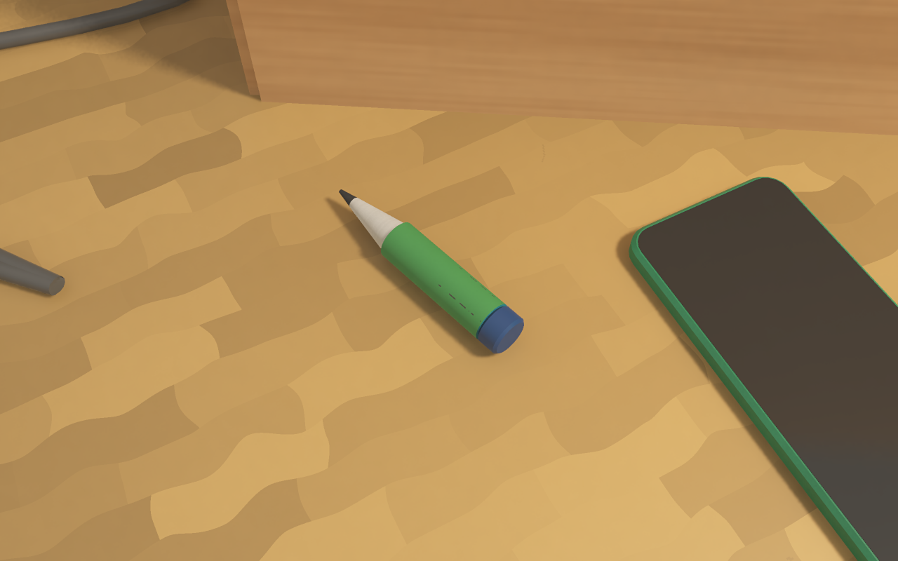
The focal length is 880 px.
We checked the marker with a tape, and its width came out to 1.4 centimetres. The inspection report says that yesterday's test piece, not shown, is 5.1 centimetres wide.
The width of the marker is 1.4 centimetres.
